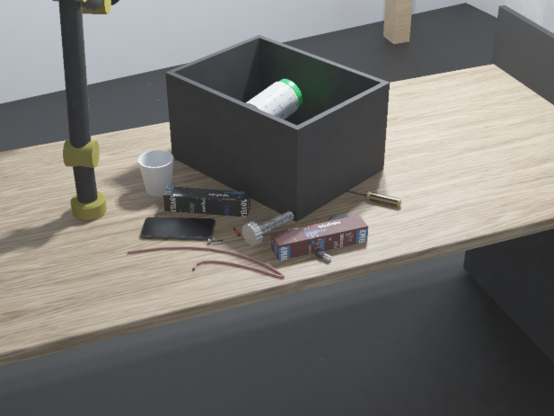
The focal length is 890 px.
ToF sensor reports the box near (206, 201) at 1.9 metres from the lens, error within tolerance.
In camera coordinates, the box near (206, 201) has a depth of 1.9 metres.
